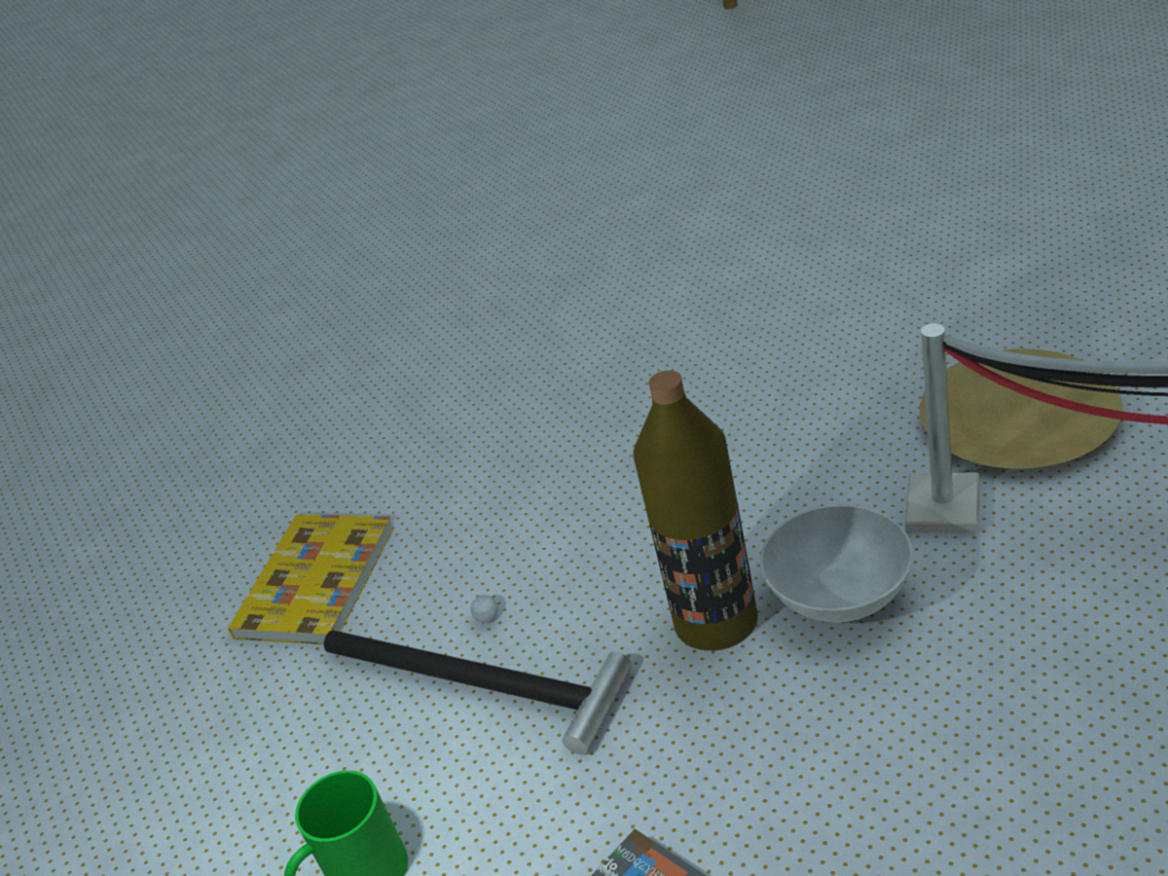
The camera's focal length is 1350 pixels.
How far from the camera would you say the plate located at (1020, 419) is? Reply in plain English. Maybe 1.54 metres.
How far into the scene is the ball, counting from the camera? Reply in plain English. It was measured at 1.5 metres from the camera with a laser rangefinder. 1.5 metres.
